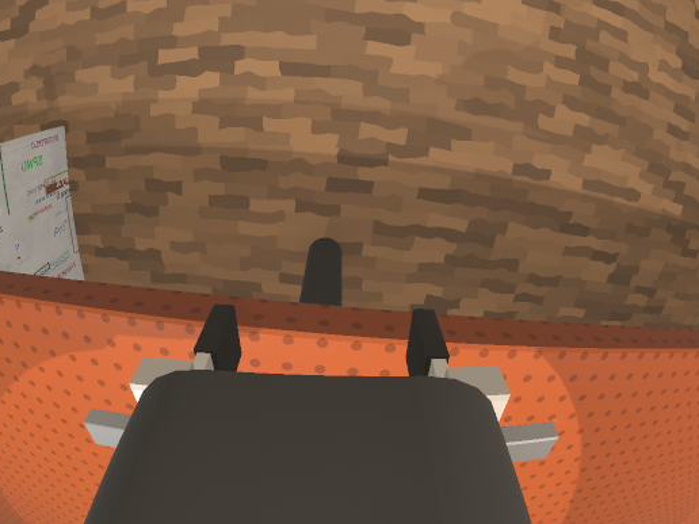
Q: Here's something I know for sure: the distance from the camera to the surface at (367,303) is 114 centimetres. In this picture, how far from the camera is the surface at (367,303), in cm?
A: 114
